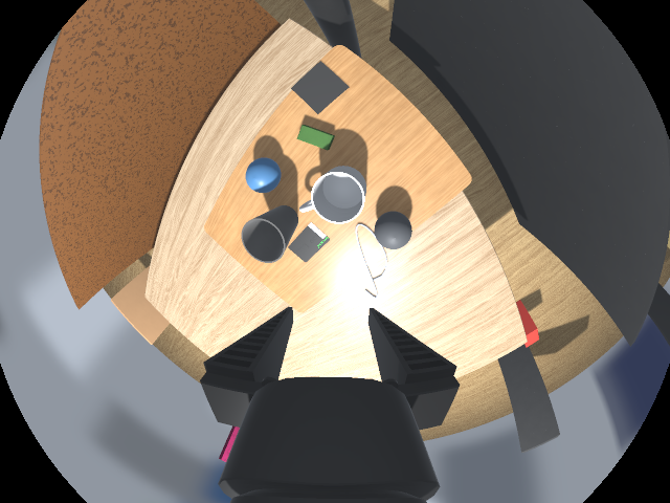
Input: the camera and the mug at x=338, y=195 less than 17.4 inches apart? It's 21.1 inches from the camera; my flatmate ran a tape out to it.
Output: No
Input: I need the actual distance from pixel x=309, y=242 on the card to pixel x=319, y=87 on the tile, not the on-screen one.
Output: About 16.3 inches
